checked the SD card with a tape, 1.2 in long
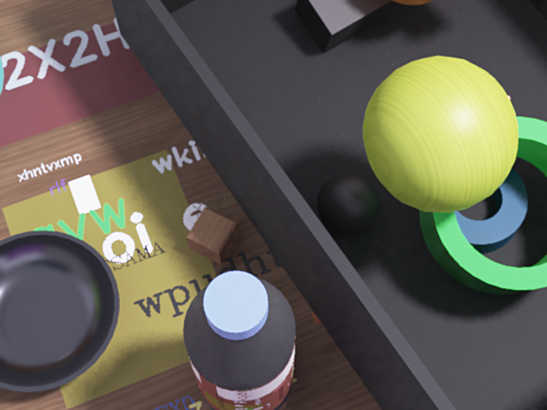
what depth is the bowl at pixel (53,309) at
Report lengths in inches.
25 in.

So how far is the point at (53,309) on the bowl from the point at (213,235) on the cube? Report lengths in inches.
4.3 in.

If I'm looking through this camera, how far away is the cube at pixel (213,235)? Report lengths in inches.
24.9 in.

